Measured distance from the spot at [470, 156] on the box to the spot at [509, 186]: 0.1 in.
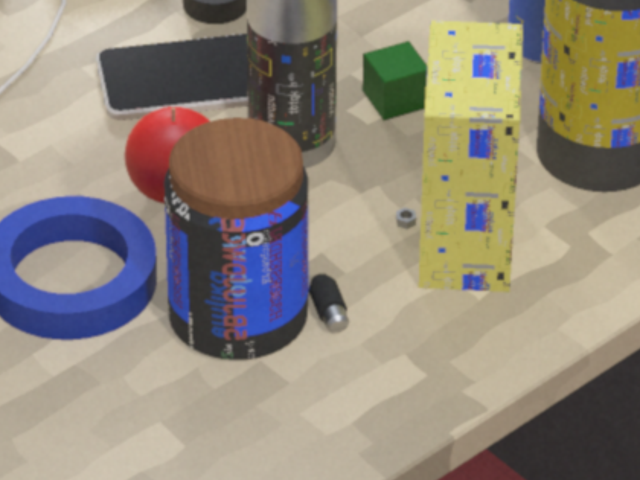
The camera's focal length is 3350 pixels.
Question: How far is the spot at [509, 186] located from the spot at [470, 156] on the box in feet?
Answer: About 0.1 feet, going by the photo. Is 0.1 in a typo?

